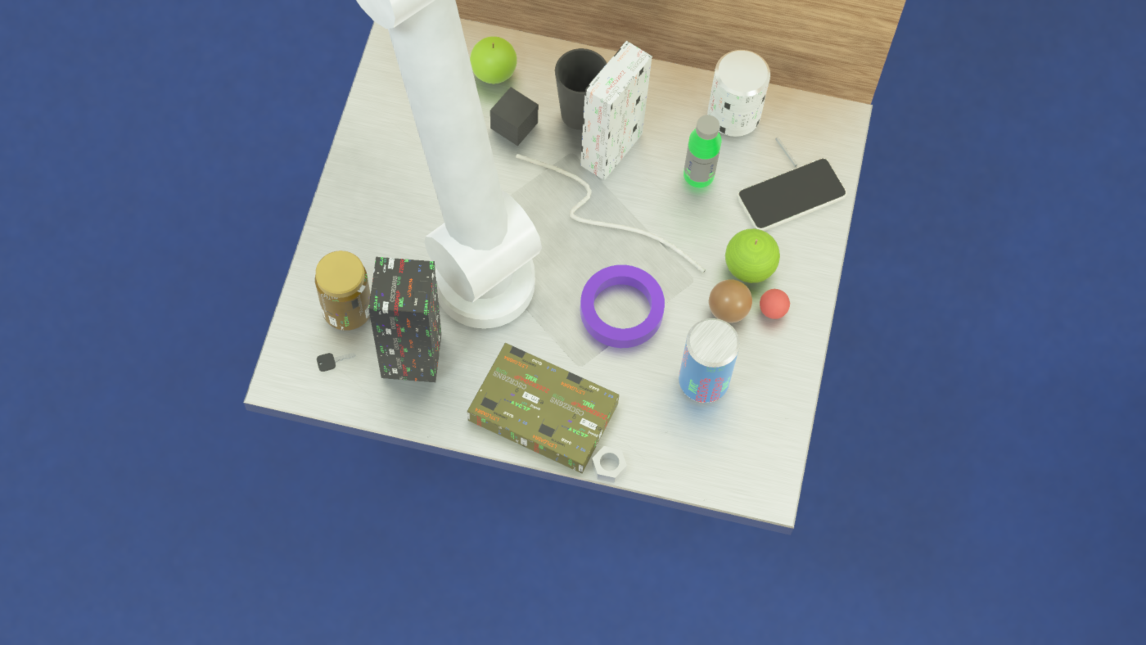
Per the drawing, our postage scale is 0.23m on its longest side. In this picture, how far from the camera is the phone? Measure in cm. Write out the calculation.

True size ≈ 14.0 cm
Edges: (745, 212), (837, 176)
Size in the image = sqrt((837 - 745)^2 + (212 - 176)^2) = 99 px
Focal length ≈ 1730 px
Depth = focal length * true size / size in the image = 1730 * 14.0 / 99 = 244.6 cm
